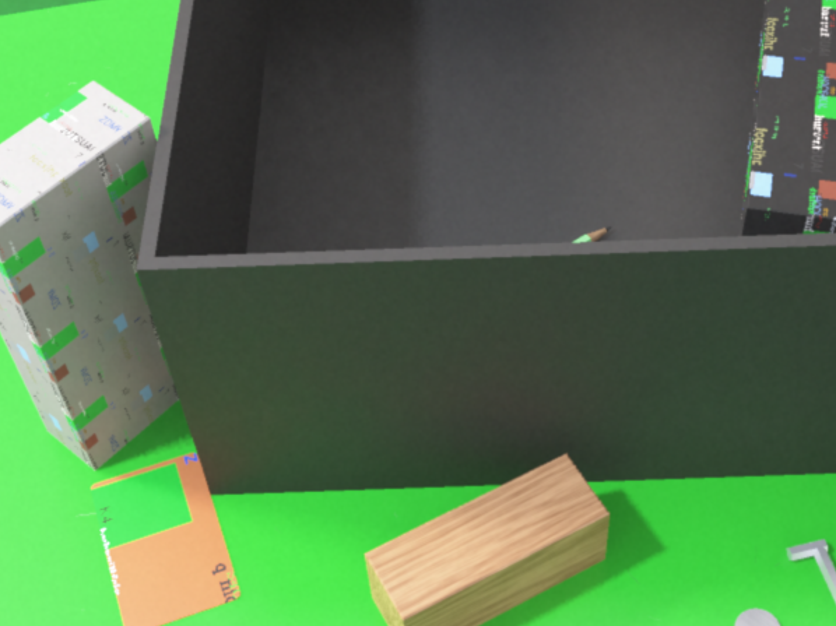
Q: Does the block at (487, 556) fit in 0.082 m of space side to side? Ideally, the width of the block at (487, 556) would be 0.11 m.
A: Yes
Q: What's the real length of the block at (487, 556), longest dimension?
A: 0.109 m
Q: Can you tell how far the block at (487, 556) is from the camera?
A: 0.602 m
